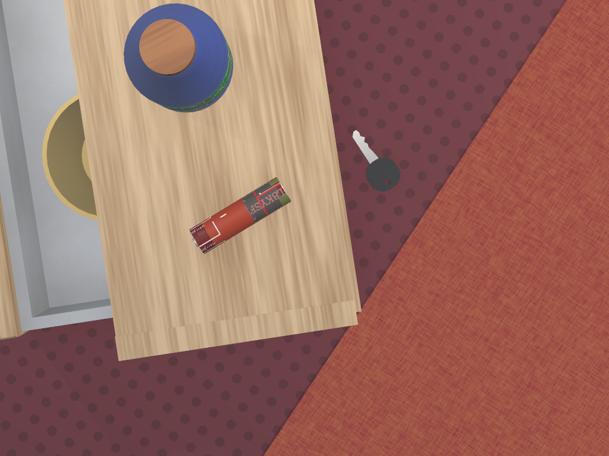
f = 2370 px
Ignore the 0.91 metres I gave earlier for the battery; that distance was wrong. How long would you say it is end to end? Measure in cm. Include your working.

Depth ≈ 149.4 cm
Edge pixels: (194, 243), (284, 188)
Size in pixels = √((284 − 194)² + (243 − 188)²) = 105 px
Real size = depth × size in pixels ÷ focal length = 149.4 × 105 ÷ 2370 = 6.6 cm
